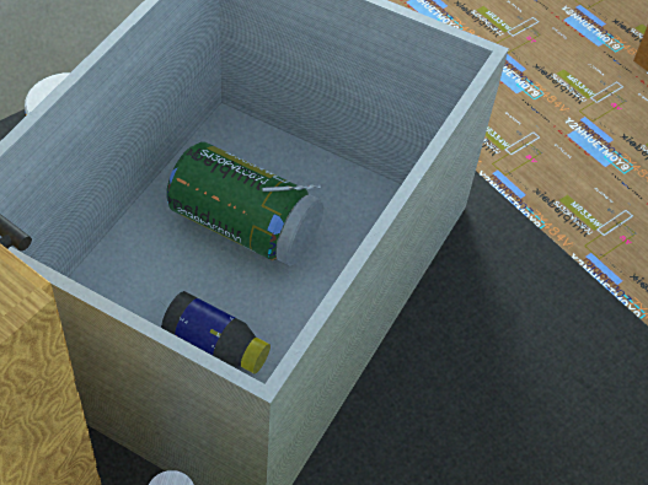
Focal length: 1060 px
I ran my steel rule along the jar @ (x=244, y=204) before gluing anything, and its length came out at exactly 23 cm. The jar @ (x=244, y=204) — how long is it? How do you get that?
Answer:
Physical size = 23.0 cm (given)
There's nothing to calculate: the length is 23.0 cm.
